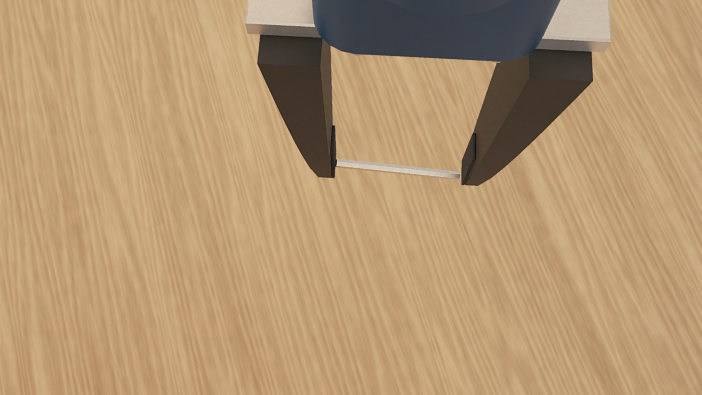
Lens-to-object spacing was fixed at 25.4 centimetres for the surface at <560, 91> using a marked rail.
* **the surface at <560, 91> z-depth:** 25.4 centimetres
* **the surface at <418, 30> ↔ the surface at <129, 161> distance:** 183.3 centimetres
